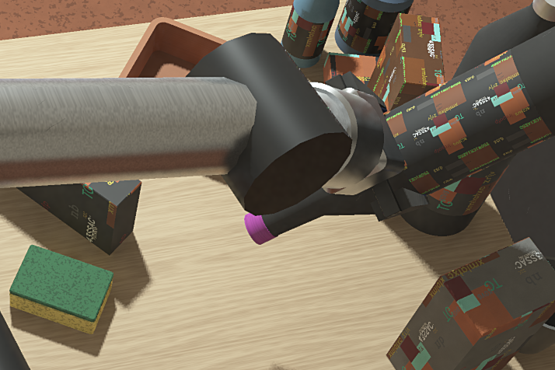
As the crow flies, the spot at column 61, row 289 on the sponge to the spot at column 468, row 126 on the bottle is 40 cm.
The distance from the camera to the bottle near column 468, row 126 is 83.3 cm.
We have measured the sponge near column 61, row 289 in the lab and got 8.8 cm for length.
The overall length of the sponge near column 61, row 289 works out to 8.8 cm.
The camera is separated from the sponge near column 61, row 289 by 102.1 cm.
